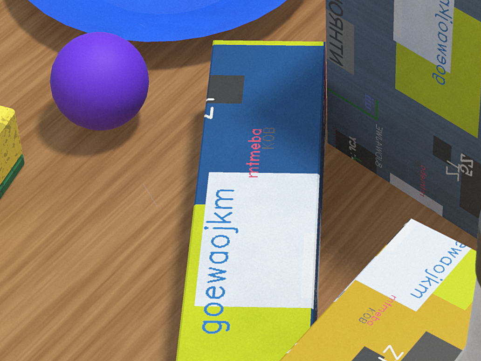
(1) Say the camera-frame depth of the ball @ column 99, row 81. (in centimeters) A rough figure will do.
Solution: 74
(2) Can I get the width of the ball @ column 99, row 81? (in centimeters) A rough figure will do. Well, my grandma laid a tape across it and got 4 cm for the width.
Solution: 4
